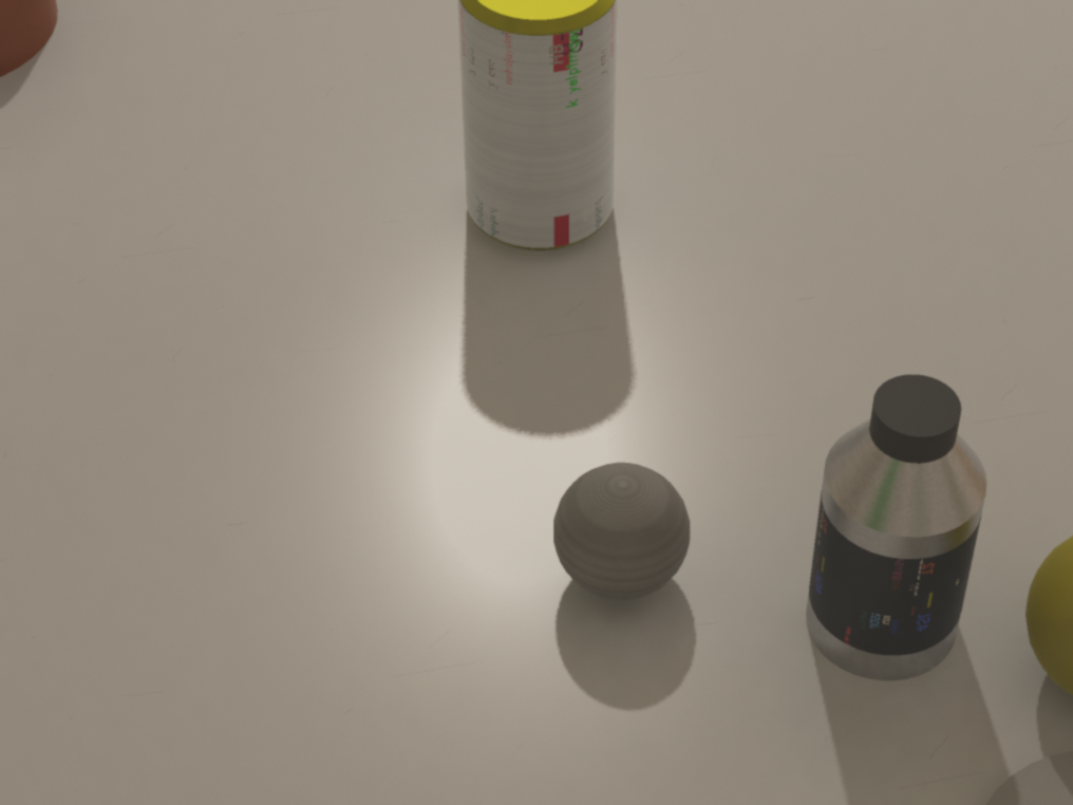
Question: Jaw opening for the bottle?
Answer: 56 millimetres

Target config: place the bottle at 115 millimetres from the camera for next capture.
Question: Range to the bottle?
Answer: 748 millimetres

